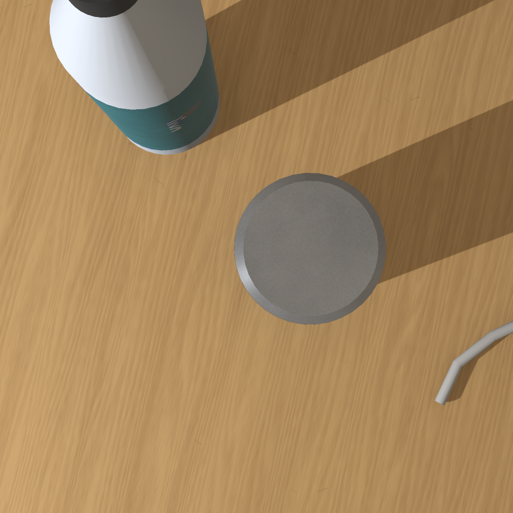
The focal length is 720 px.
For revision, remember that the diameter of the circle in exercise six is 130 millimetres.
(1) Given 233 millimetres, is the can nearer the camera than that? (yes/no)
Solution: No
